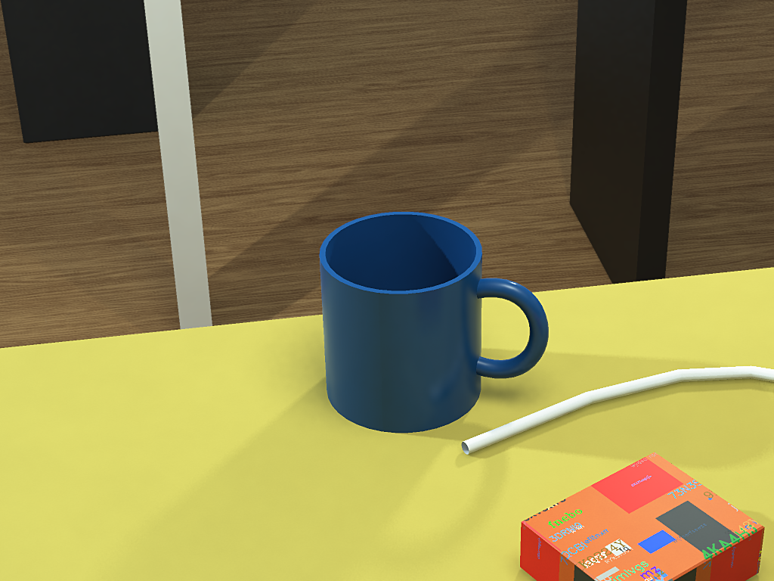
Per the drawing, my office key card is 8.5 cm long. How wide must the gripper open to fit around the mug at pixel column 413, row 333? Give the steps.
Depth ≈ 81.3 cm
Endpoints: (324, 326), (545, 314)
Size in pixels = √((545 - 324)² + (326 - 314)²) = 221 px
Focal length ≈ 1580 px
Physical size = depth · size in pixels / focal length = 81.3 · 221 / 1580 = 11.4 cm
